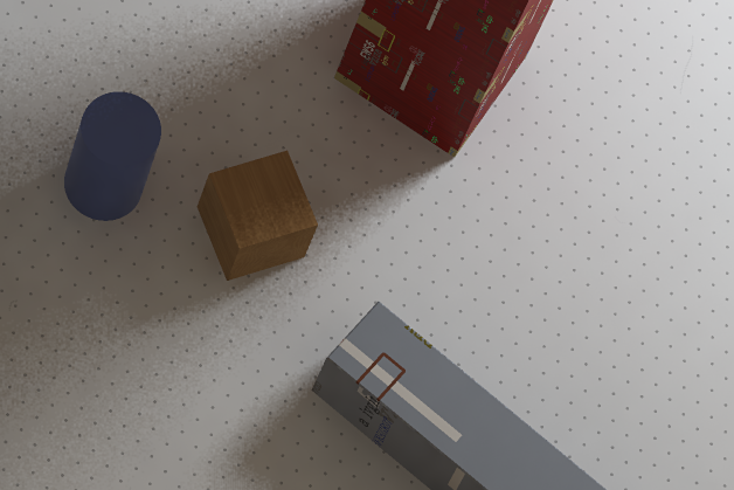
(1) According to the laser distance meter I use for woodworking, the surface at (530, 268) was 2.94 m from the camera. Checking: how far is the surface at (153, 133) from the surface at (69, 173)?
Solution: 0.07 m.
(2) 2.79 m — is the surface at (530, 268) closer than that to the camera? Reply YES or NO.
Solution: NO.
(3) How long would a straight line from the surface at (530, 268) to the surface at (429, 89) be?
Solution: 0.12 m.
